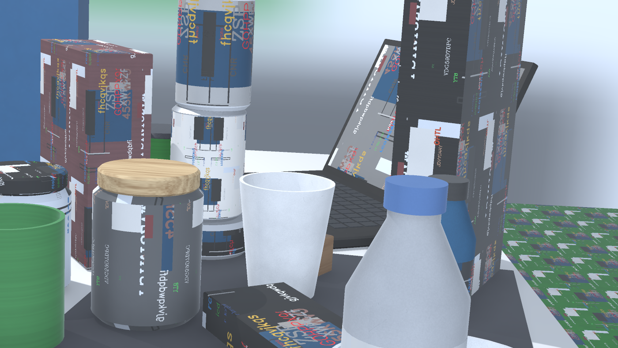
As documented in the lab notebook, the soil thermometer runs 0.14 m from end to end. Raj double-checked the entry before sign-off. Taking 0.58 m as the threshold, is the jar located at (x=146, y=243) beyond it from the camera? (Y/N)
Y
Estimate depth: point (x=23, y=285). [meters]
0.67
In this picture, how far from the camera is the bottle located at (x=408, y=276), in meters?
0.44
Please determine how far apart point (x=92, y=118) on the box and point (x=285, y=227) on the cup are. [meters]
0.2
